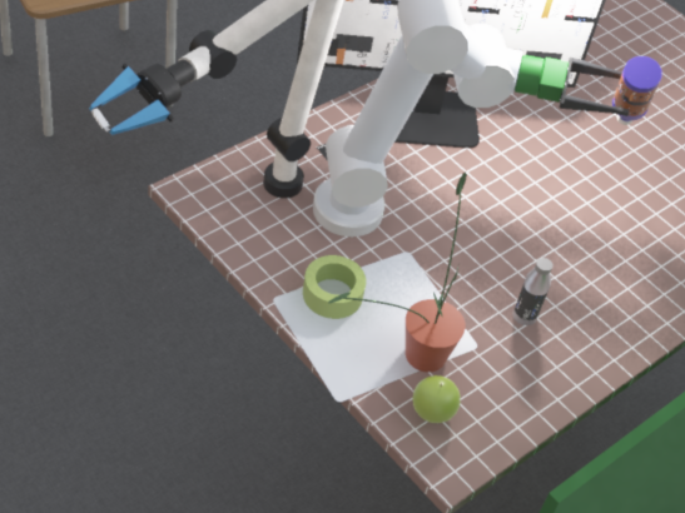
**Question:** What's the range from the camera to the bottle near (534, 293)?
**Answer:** 2.3 m

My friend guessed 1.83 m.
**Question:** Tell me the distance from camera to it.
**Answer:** 2.3 m

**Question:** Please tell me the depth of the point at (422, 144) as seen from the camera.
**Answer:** 2.65 m

